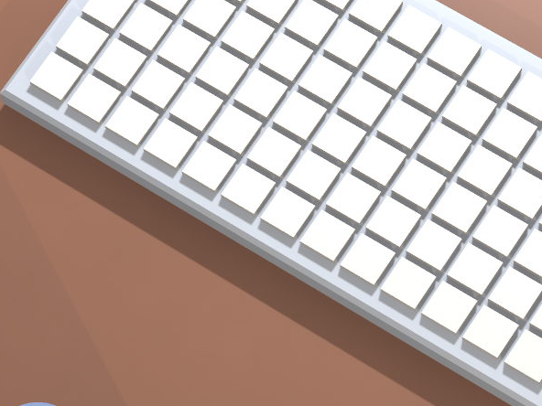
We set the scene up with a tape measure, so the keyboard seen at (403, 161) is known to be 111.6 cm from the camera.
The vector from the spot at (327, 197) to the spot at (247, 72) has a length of 5.9 cm.
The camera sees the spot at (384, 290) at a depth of 109.6 cm.
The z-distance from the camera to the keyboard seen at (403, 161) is 111.6 cm.
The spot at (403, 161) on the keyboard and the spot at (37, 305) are 14.5 cm apart.
